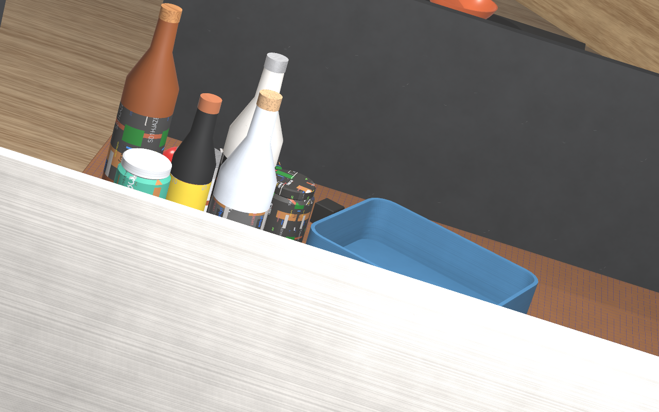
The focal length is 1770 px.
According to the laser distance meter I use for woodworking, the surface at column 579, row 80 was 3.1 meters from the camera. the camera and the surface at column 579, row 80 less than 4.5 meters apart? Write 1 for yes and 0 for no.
1
